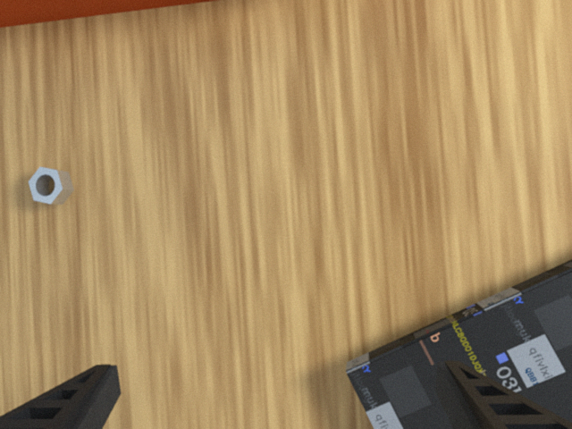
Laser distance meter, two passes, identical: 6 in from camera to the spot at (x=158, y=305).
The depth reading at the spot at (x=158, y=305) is 6 in.
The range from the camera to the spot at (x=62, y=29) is 6.3 in.
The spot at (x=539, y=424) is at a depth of 2.5 in.
